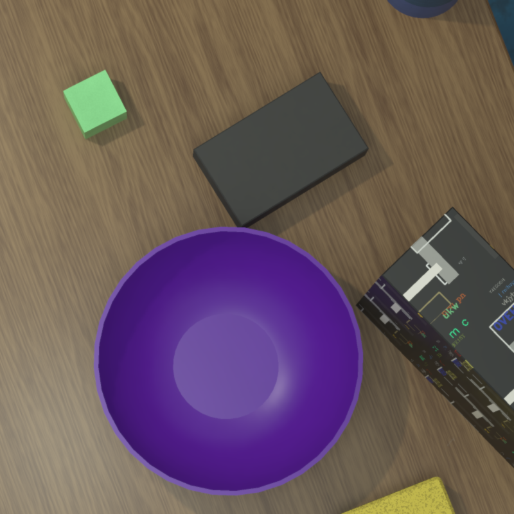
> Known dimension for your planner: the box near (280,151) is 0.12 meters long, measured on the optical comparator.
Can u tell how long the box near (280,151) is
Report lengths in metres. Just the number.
0.12
